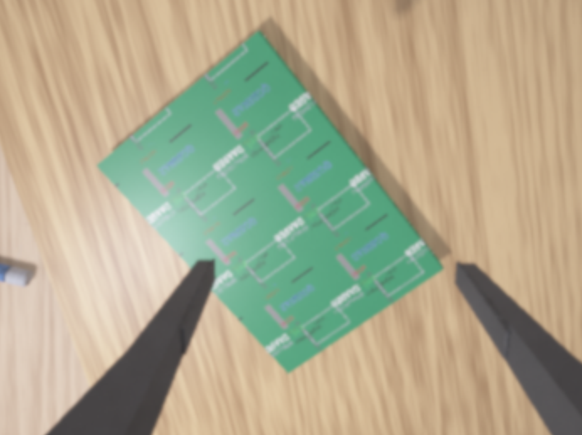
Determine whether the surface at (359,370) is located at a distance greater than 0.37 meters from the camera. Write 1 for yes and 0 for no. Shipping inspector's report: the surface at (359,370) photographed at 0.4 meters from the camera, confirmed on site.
1
